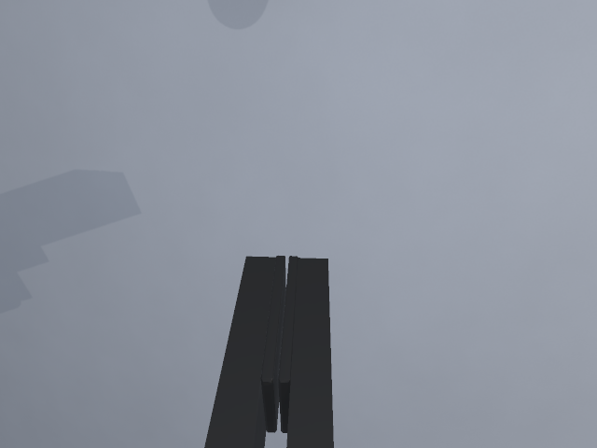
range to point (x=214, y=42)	18.6 centimetres
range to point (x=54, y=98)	21.8 centimetres
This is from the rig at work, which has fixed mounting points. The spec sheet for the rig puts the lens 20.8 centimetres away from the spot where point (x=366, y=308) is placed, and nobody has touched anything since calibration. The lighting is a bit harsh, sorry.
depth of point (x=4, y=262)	26.4 centimetres
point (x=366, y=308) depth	20.8 centimetres
